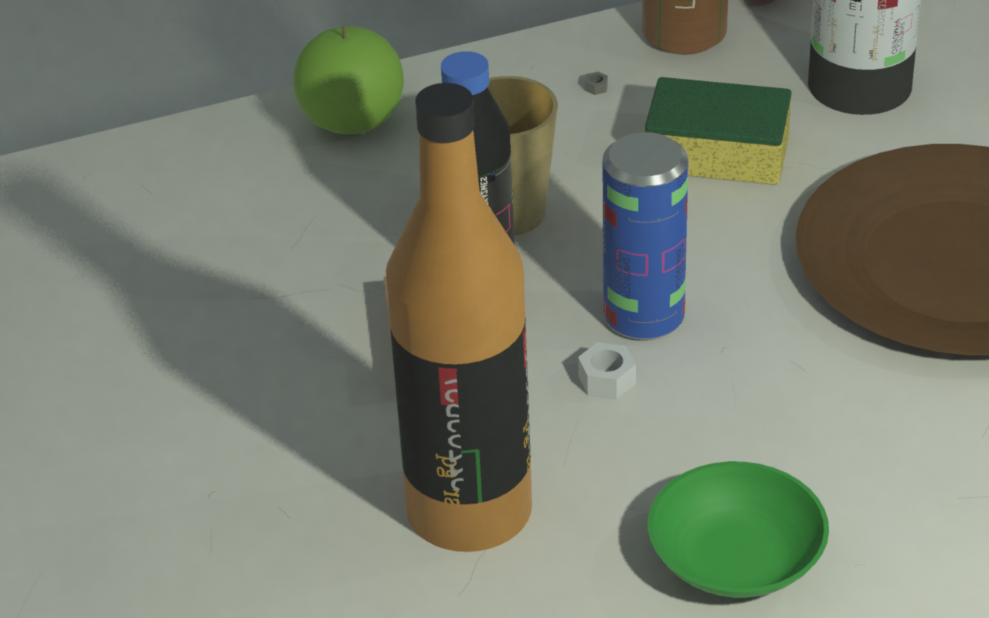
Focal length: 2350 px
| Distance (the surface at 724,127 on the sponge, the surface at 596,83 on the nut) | 0.4 feet |
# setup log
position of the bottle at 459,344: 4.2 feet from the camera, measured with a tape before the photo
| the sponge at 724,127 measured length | 0.3 feet |
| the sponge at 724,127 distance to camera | 5.3 feet |
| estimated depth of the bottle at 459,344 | 4.2 feet |
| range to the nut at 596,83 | 5.7 feet |
